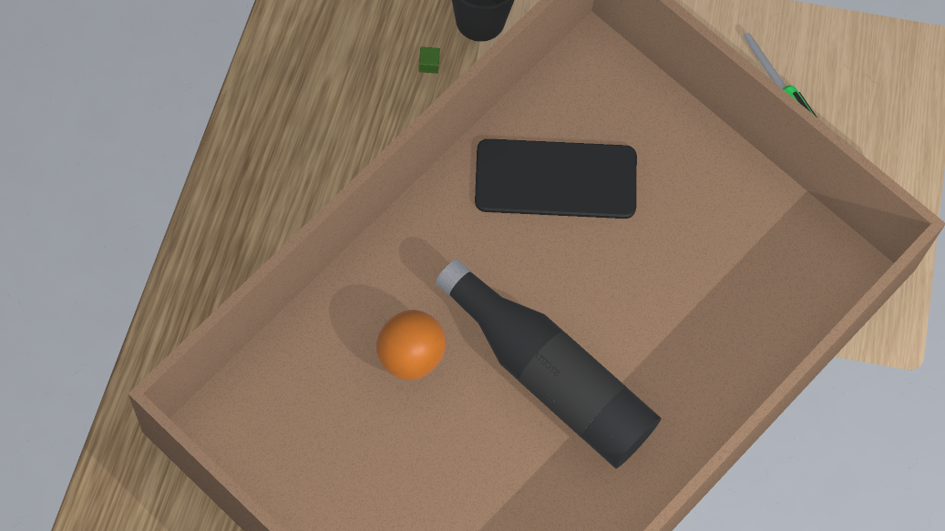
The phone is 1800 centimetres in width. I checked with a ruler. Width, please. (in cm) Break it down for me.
1800 centimetres can't be right, so I'll go by the picture.
Depth ≈ 204.5 cm
Edge pixels: (554, 215), (558, 142)
Span in pixels = √((558 - 554)² + (215 - 142)²) = 73 px
Focal length ≈ 2200 px
Actual span = depth × span in pixels / focal length = 204.5 × 73 / 2200 = 6.8 cm
